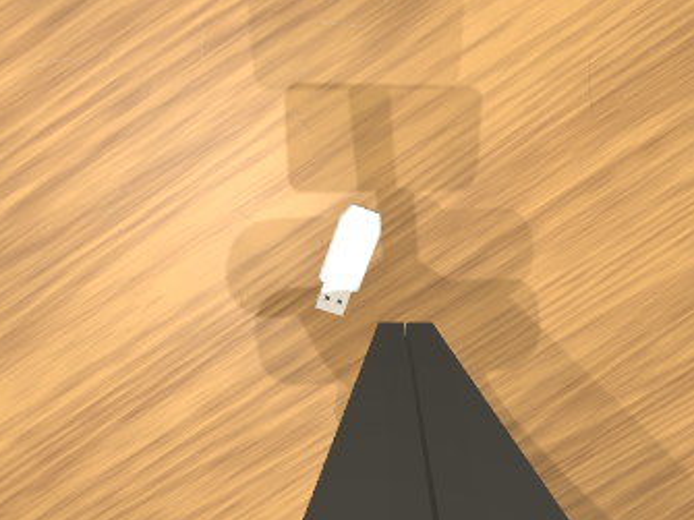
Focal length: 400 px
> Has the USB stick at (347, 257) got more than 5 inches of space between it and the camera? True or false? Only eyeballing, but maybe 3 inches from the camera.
true
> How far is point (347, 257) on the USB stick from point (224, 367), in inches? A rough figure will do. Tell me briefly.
About 3 inches, straight-line.
